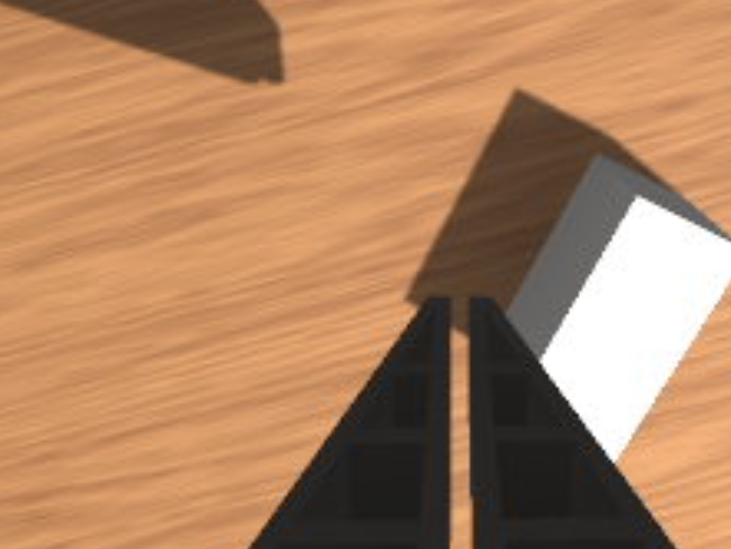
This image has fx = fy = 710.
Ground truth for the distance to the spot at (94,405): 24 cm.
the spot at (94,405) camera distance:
24 cm
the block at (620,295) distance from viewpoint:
15.9 cm
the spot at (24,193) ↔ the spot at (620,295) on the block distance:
16.6 cm
